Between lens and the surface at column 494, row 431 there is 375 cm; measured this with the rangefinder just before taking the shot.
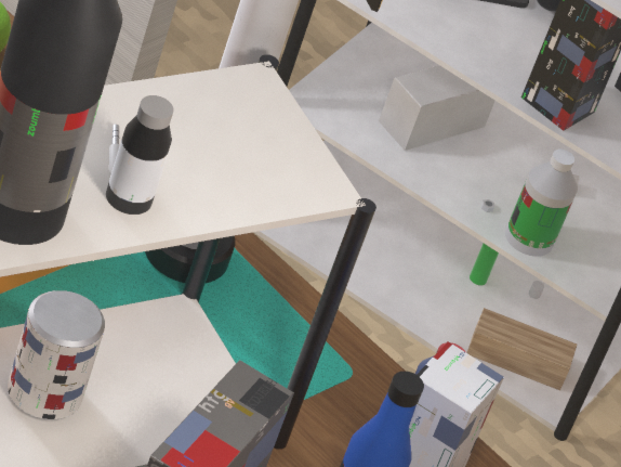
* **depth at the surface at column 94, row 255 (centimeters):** 241
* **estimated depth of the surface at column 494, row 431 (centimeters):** 375
